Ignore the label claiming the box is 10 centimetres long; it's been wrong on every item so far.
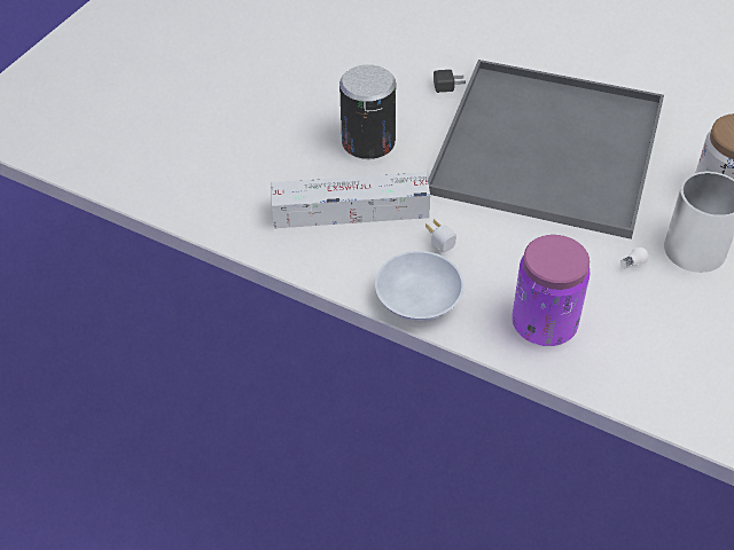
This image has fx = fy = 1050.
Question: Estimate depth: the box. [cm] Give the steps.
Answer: Physical span ~ 19.9 cm
Endpoints: (271, 205), (429, 195)
Apparent span = sqrt((429 - 271)**2 + (205 - 195)**2) = 158 px
Depth = focal length * physical span / apparent span = 1050 * 19.9 / 158 = 132.2 cm
